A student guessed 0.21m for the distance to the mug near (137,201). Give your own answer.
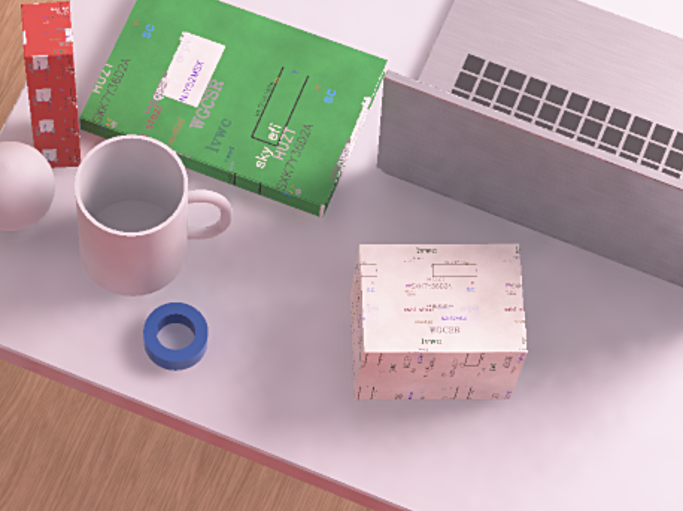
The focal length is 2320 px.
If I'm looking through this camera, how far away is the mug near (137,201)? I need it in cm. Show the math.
Real span ≈ 11.7 cm
Opposite edges: (83, 162), (183, 262)
Span in the image = √((183 − 83)² + (262 − 162)²) = 141 px
Distance from the camera = focal length × real span / span in the image = 2320 × 11.7 / 141 = 192.5 cm
